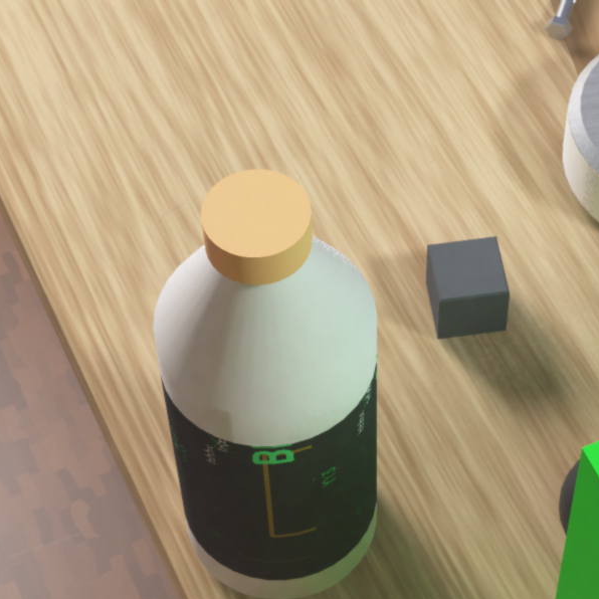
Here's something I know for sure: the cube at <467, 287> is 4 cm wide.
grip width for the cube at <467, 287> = 4 cm
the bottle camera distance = 76 cm
